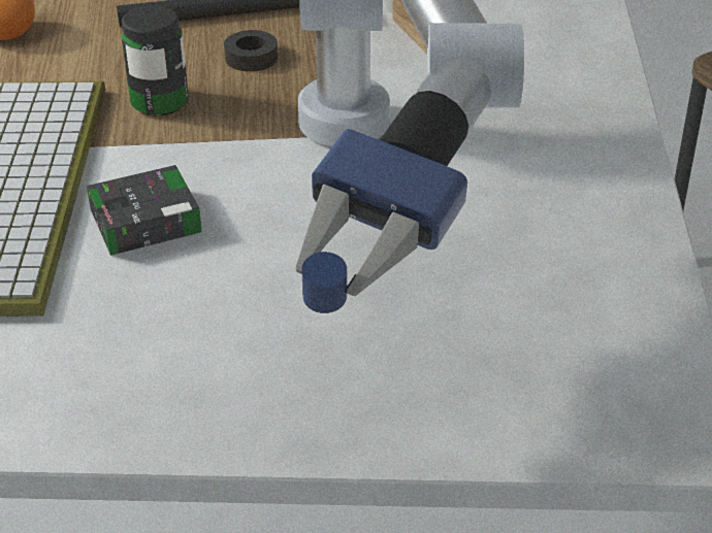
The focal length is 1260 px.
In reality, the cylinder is 31 millimetres wide.
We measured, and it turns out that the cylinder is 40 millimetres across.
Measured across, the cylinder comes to 40 millimetres.
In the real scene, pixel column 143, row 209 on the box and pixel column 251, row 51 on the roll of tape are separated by 396 millimetres, point to point.
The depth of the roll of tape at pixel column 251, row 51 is 1758 millimetres.
